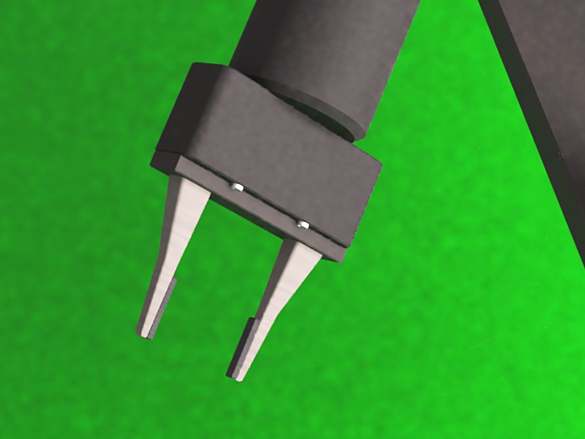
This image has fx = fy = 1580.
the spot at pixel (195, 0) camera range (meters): 2.33
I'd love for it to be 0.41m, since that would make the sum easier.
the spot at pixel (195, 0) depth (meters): 2.33
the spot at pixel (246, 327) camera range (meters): 0.57
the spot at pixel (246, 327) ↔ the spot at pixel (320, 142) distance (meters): 0.07
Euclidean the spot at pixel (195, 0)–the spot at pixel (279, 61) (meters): 1.81
